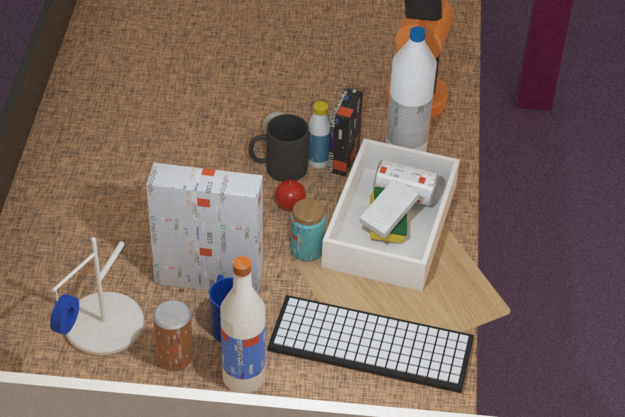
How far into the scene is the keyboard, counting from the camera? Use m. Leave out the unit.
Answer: 2.46
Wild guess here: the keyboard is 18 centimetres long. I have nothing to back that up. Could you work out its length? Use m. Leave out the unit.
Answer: 0.36
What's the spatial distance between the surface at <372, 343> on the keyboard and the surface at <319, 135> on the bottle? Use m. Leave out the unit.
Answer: 0.49
